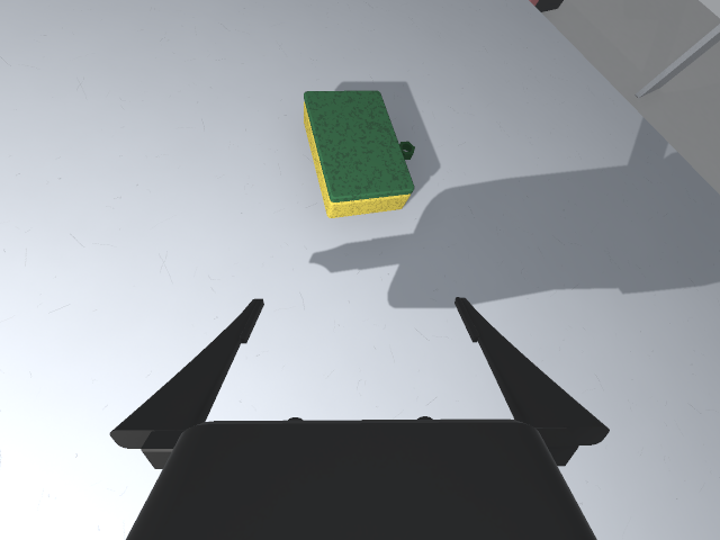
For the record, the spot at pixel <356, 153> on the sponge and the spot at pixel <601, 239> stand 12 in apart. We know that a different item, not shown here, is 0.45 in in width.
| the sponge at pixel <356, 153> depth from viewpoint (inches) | 10 |
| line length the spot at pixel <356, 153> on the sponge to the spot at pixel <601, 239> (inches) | 12 |
